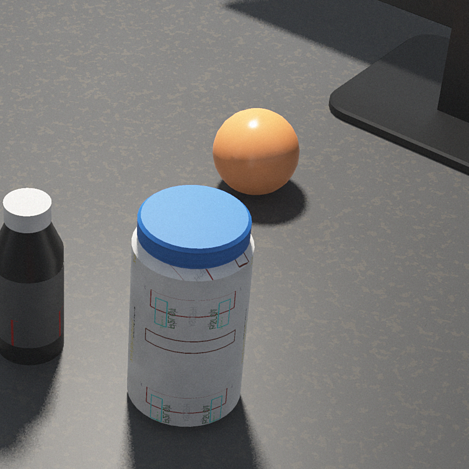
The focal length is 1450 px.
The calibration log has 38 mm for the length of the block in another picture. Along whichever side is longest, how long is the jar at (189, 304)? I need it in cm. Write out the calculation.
Distance from the camera ≈ 88.5 cm
Endpoints: (186, 426), (195, 185)
Span in the image = √((195 - 186)² + (426 - 185)²) = 241 px
True span = distance from the camera × span in the image / focal length = 88.5 × 241 / 1450 = 14.7 cm
